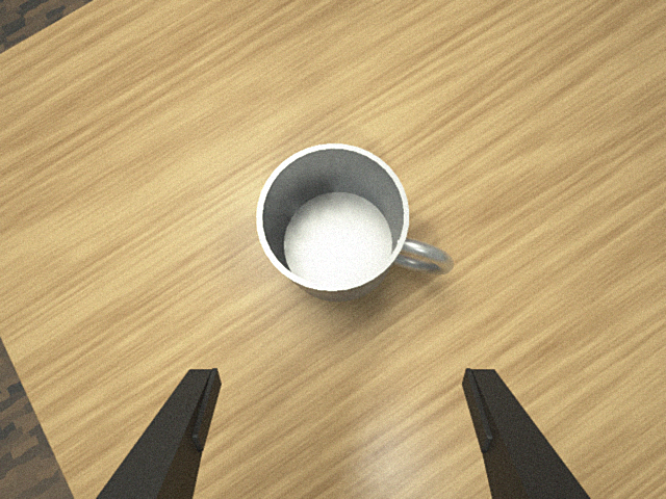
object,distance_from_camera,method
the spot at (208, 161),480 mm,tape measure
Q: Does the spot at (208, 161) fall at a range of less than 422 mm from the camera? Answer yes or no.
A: no
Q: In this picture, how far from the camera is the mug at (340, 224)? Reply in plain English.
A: That's 451 mm.
